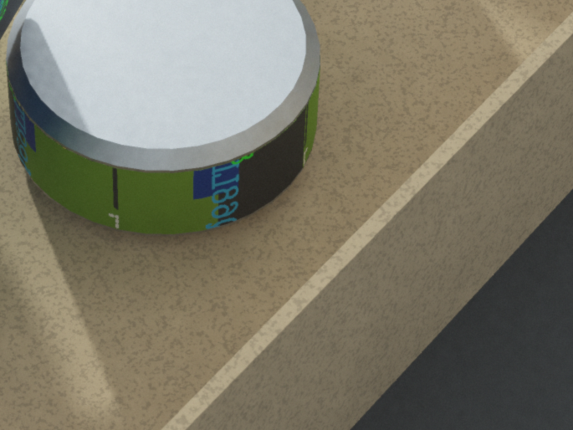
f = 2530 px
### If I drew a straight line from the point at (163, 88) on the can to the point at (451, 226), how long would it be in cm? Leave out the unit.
9

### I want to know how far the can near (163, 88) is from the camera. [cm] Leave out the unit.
66.9

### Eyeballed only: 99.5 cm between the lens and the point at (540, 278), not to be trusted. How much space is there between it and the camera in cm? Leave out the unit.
68.1

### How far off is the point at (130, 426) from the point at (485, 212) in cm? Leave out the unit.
10.6

